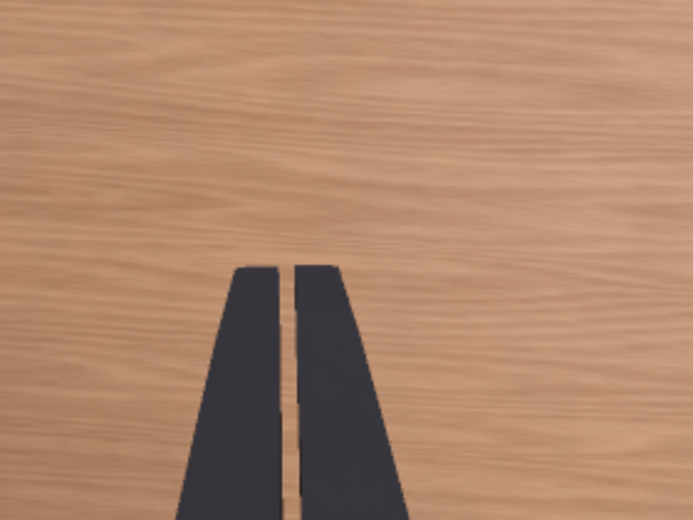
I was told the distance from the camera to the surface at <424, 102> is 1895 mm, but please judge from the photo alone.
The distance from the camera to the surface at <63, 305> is 236 mm.
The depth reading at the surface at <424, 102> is 244 mm.
